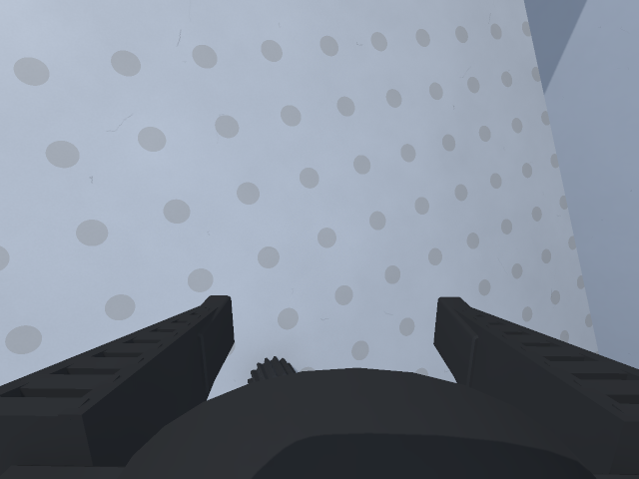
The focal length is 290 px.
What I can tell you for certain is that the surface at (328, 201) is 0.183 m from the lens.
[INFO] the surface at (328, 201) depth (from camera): 0.183 m
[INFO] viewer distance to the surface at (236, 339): 0.162 m
